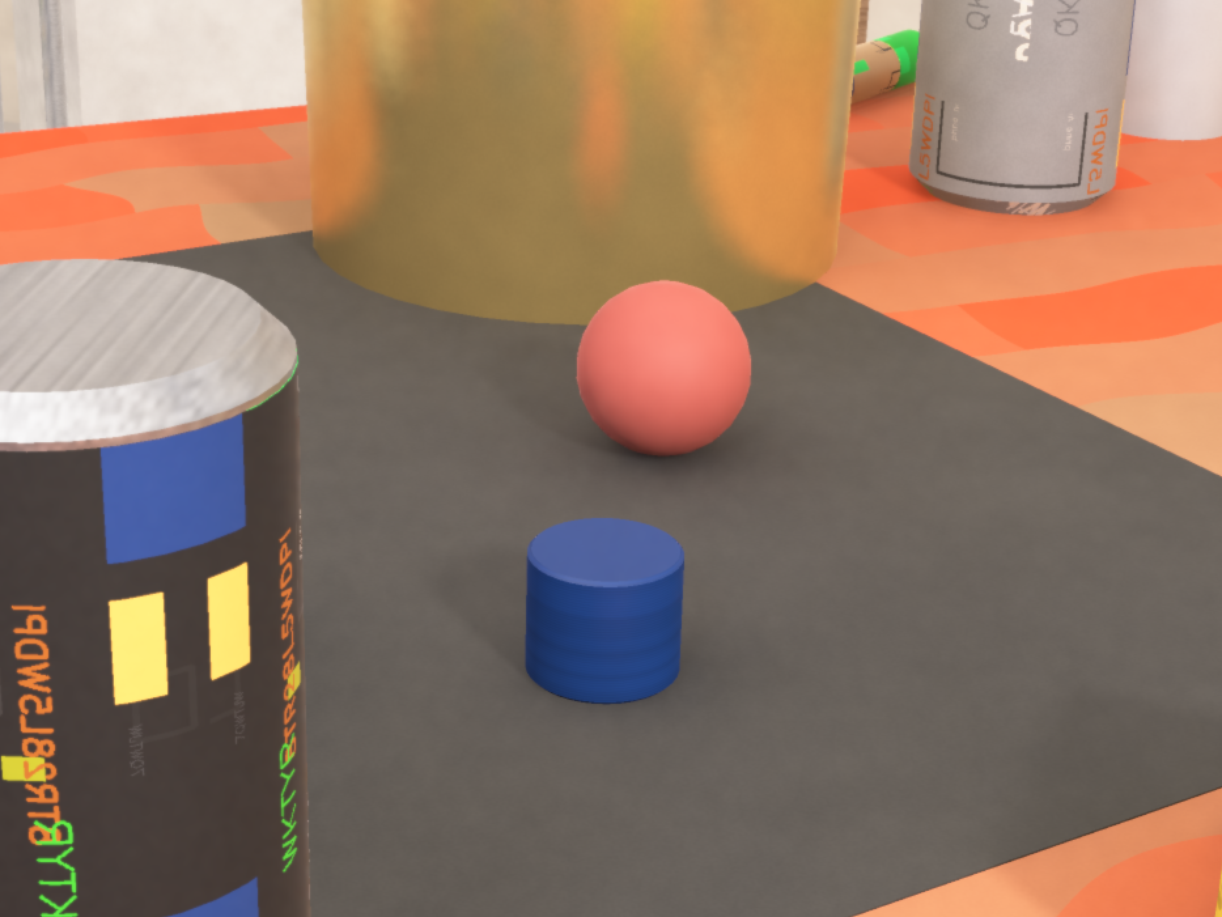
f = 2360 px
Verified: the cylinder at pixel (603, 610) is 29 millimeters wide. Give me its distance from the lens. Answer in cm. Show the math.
True size ≈ 2.9 cm (your figure)
Opposite edges: (526, 609), (680, 612)
Apparent size = √((680 − 526)² + (612 − 609)²) = 154 px
Depth = focal length × true size / apparent size = 2360 × 2.9 / 154 = 44.4 cm
